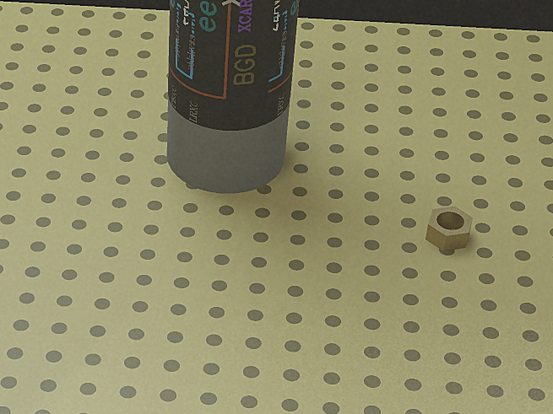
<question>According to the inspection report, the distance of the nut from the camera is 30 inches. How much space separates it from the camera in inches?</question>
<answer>30 inches.</answer>
